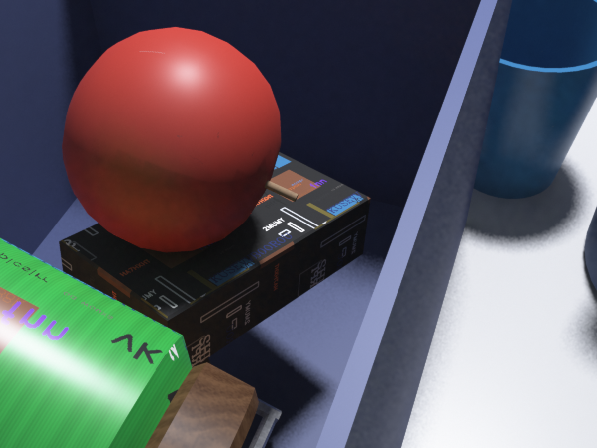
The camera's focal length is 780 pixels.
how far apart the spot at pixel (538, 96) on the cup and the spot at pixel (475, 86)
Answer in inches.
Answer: 5.4
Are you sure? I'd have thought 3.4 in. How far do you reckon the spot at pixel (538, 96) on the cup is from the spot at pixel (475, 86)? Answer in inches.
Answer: 5.4
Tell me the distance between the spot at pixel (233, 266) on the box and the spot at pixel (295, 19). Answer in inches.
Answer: 5.7
